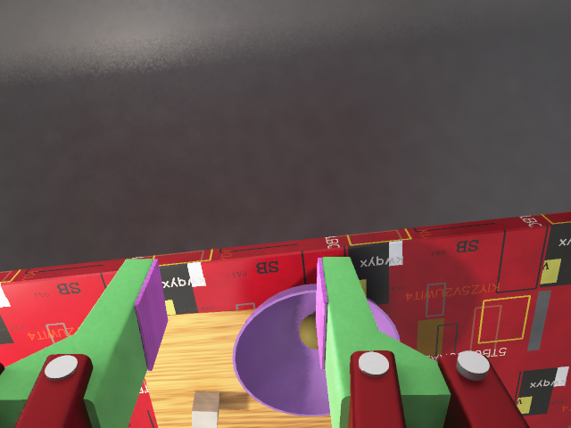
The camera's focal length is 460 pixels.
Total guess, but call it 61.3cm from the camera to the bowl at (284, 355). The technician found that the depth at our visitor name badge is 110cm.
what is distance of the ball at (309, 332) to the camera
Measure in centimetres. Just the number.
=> 50.4
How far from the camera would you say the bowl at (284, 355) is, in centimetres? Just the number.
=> 55.6
